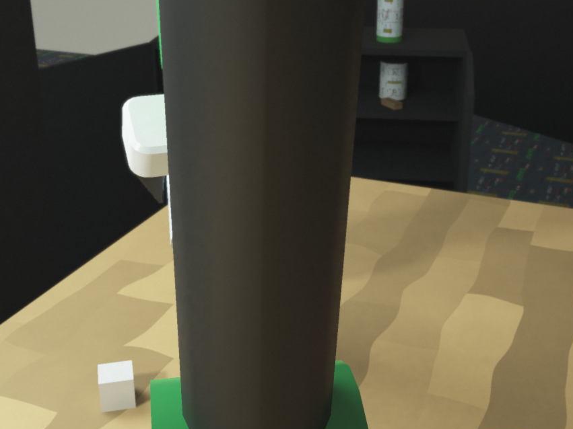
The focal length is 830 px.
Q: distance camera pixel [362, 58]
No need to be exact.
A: The camera is 2.39 meters from pixel [362, 58].
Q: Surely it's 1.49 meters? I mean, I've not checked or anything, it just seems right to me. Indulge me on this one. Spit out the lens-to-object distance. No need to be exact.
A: Somewhere near 2.39 meters.
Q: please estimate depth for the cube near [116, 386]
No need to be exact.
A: I'd say 0.65 meters.
